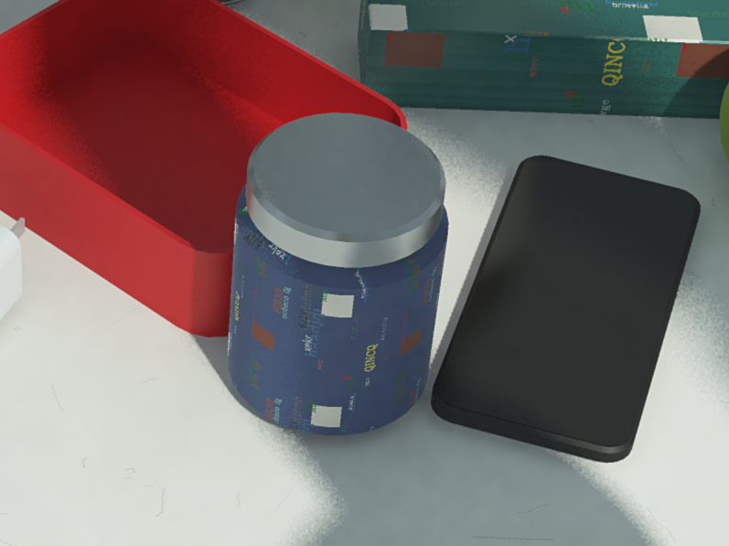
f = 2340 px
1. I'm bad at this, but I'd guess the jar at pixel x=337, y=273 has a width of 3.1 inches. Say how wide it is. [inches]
2.8
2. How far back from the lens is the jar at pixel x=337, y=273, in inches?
30.5
